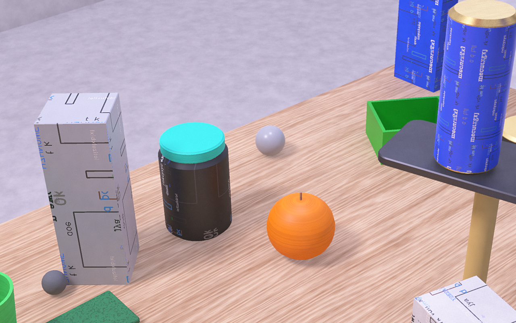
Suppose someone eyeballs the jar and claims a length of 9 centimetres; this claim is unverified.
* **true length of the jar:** 14 centimetres.
